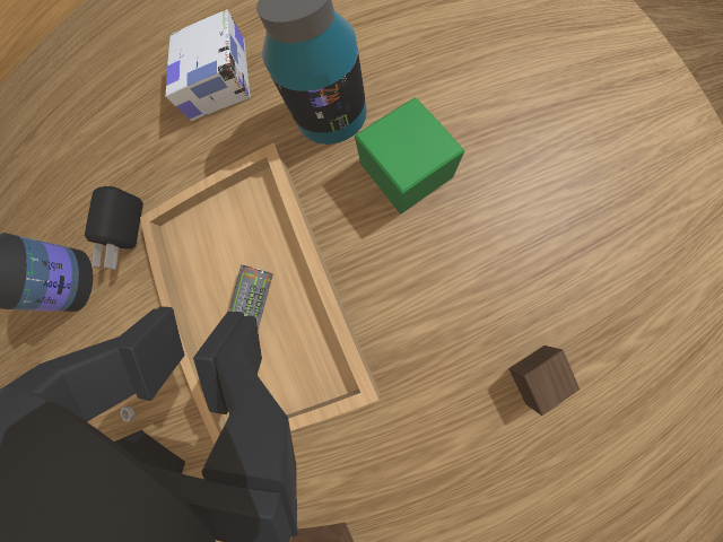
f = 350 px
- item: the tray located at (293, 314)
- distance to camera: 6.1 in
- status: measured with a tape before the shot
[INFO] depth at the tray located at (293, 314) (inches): 6.1
